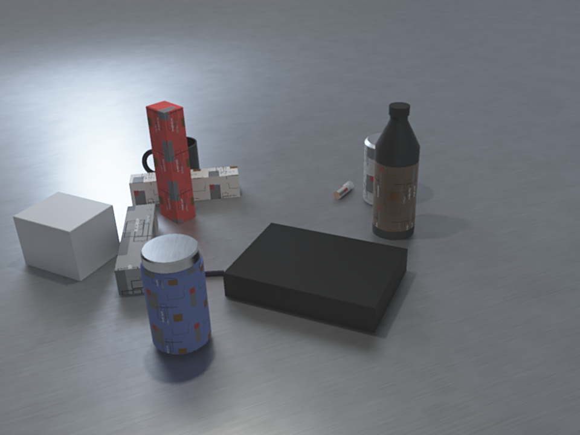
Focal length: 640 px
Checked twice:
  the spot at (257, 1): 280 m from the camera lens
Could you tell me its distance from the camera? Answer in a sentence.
That 280 m doesn't fit this picture. I'd estimate 282 centimeters.
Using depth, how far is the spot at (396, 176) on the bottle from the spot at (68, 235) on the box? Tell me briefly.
~46.8 centimeters
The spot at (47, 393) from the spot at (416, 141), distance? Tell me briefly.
Around 58.8 centimeters, point to point.
